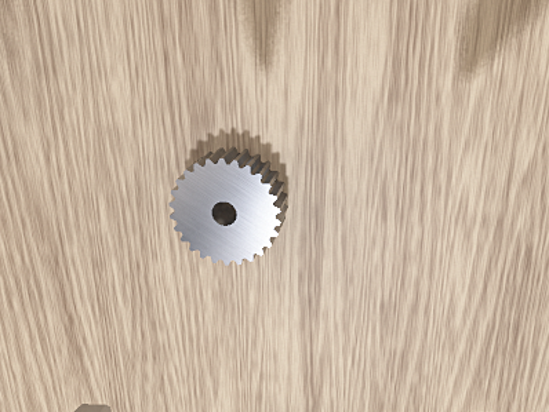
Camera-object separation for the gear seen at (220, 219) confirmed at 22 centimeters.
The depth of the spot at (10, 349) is 28 centimeters.
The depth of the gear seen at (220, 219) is 22 centimeters.
